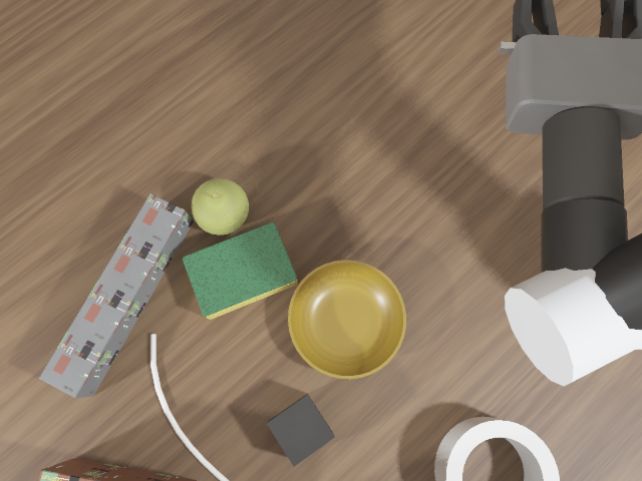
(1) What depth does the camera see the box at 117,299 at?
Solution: about 0.544 m
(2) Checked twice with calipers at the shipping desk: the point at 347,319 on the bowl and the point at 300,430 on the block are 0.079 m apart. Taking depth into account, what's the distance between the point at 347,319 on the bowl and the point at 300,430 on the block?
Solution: 0.079 m
